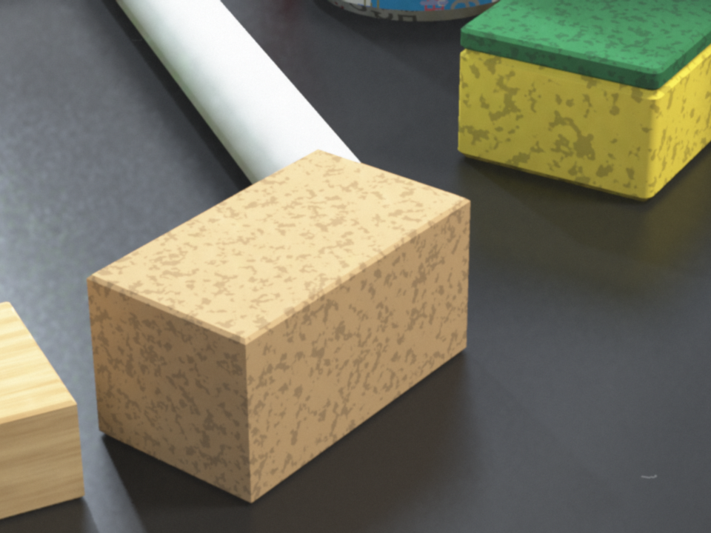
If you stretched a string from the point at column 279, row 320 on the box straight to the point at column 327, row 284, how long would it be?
about 16 mm

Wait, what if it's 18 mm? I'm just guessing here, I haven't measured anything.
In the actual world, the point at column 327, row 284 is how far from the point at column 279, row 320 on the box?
about 16 mm

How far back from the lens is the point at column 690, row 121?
about 523 mm

